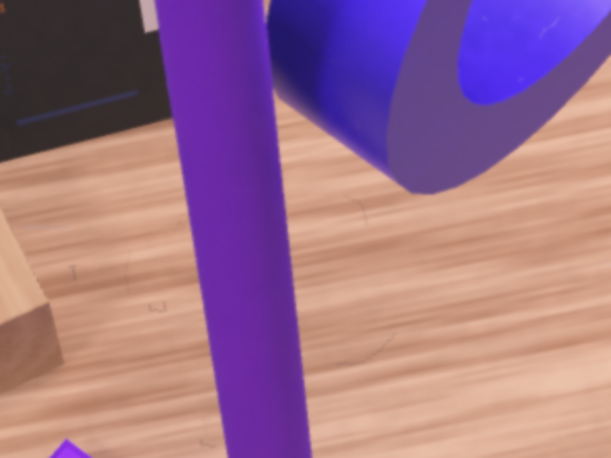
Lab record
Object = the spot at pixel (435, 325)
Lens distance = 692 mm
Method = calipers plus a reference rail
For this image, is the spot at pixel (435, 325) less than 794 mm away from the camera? yes
